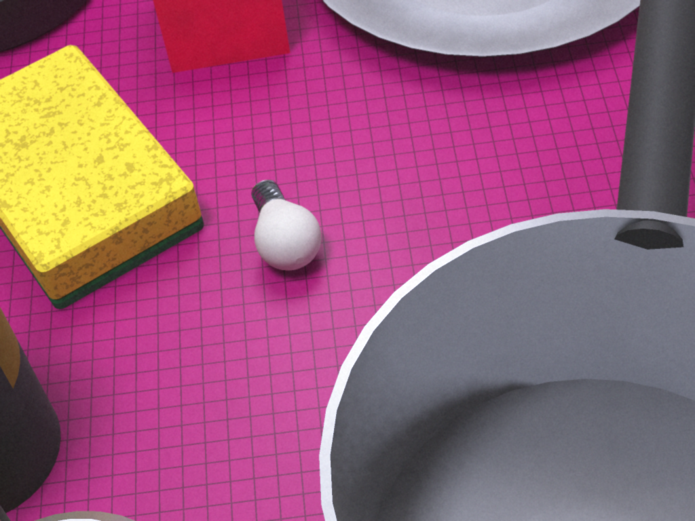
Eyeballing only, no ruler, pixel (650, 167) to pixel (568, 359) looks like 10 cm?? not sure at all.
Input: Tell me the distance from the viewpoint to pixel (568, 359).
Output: 44.8 cm
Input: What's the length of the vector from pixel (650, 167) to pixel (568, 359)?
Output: 8.5 cm
